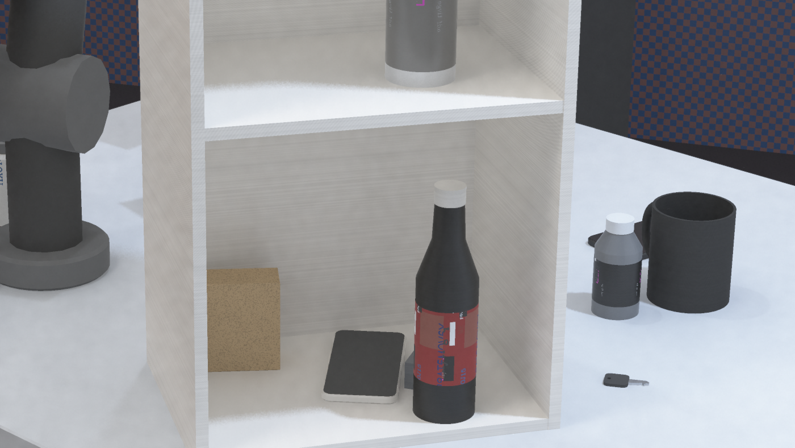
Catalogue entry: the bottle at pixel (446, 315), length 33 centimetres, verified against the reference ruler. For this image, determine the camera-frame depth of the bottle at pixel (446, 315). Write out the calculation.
True span ≈ 33.0 cm, as given
Edges: (443, 423), (450, 180)
Apparent span = √((450 - 443)² + (423 - 180)²) = 243 px
Focal length ≈ 2280 px
Depth = focal length · true span / apparent span = 2280 · 33.0 / 243 = 309.6 cm
